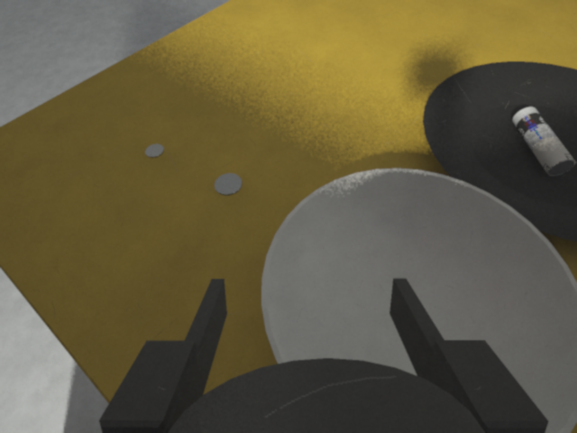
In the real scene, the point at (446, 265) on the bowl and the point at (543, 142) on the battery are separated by 16 cm, point to point.
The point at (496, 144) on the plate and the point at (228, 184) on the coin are 26 cm apart.
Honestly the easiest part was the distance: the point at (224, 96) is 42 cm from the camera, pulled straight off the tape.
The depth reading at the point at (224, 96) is 42 cm.
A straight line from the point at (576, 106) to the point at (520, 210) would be 18 cm long.
